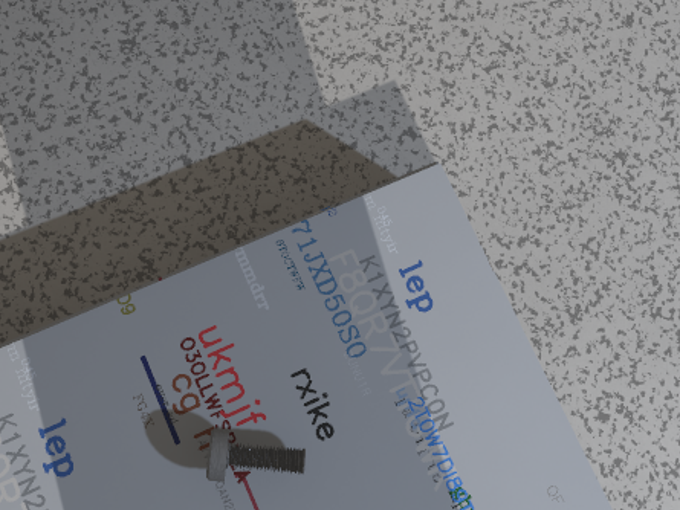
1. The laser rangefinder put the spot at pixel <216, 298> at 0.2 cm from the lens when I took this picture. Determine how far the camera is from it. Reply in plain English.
Roughly 0.201m. The 0.2 cm figure must have the wrong number or unit.
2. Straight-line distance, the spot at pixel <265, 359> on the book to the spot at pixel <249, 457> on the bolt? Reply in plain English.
About 0.024m.
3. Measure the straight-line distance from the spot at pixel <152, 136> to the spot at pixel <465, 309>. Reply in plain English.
Looks like 0.101m.
